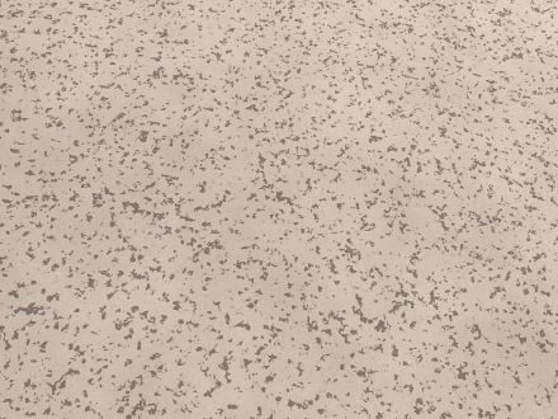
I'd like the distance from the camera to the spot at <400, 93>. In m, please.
0.25

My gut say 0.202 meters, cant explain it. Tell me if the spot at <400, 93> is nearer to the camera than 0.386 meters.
yes

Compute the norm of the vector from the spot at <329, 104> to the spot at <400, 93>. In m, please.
0.031

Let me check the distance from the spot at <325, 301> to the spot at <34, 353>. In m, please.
0.09

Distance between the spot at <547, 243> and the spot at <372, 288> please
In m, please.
0.069

